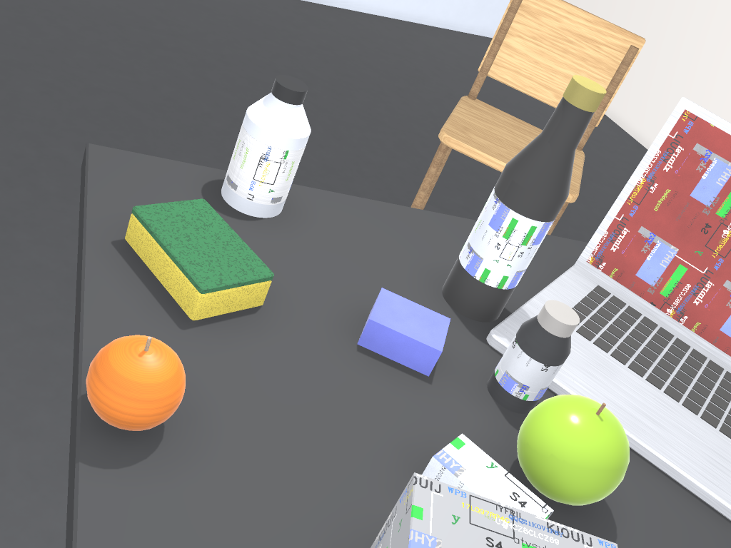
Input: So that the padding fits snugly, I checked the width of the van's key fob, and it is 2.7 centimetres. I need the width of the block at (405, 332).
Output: 6.4 centimetres.
